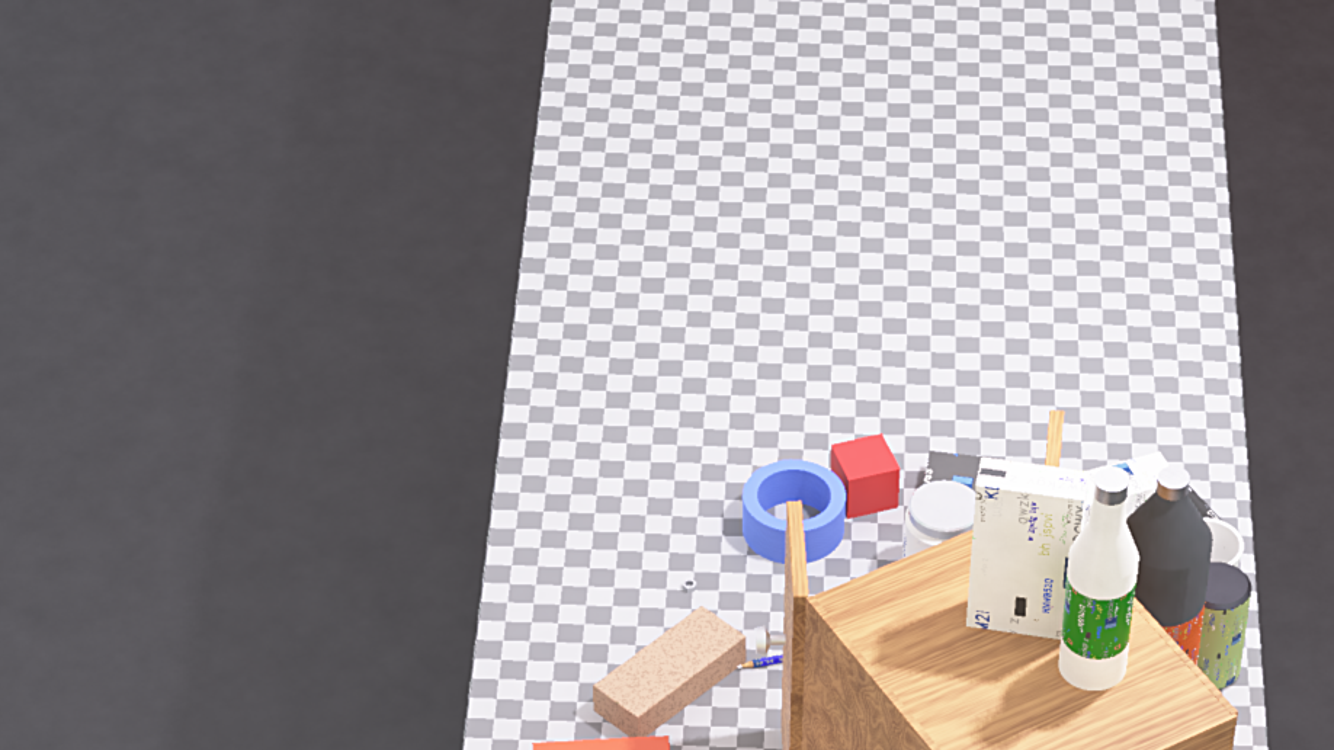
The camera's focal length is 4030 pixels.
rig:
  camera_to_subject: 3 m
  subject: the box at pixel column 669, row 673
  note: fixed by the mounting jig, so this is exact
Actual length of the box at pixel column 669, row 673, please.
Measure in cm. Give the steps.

Distance from the camera = 300.0 cm, as given
Edges: (607, 720), (732, 626)
Apparent size = sqrt((732 - 607)**2 + (720 - 626)**2) = 156 px
Physical size = distance from the camera * apparent size / focal length = 300.0 * 156 / 4030 = 11.6 cm
